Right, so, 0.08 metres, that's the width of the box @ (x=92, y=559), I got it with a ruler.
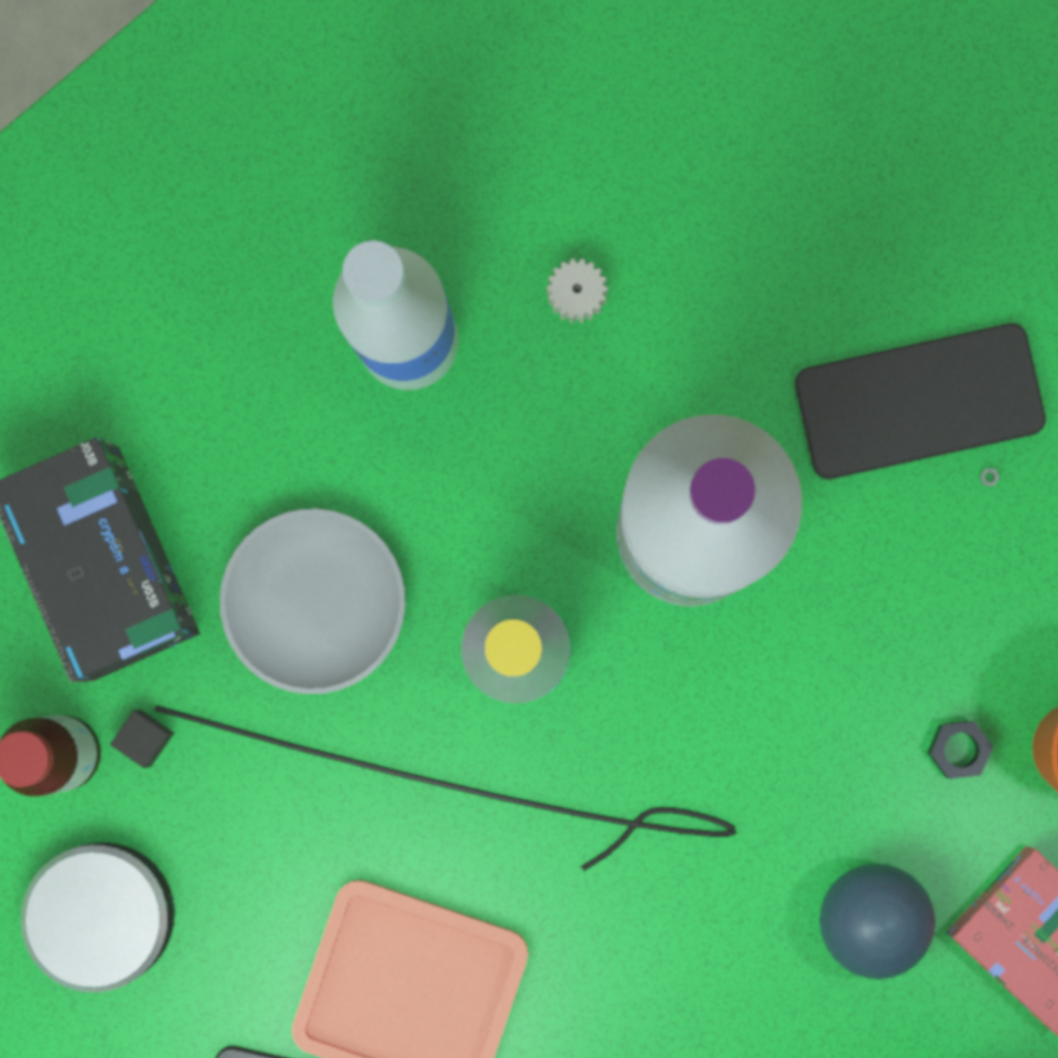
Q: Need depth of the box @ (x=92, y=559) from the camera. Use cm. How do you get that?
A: Physical size ≈ 8.0 cm (as stated)
Opposite edges: (29, 587), (155, 532)
Apparent size = sqrt((155 - 29)^2 + (587 - 532)^2) = 137 px
Focal length ≈ 2250 px
Distance from the camera = focal length * physical size / apparent size = 2250 * 8.0 / 137 = 131.4 cm
